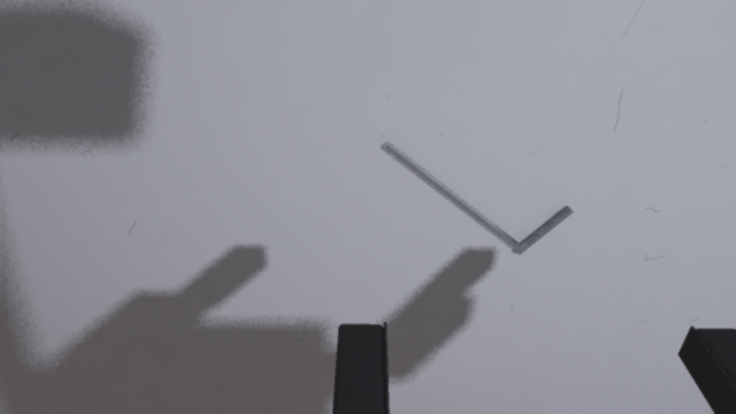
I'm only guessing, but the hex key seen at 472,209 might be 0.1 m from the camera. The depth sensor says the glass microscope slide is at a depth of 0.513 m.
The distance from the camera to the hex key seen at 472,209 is 0.21 m.
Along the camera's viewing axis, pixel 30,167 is 0.201 m out.
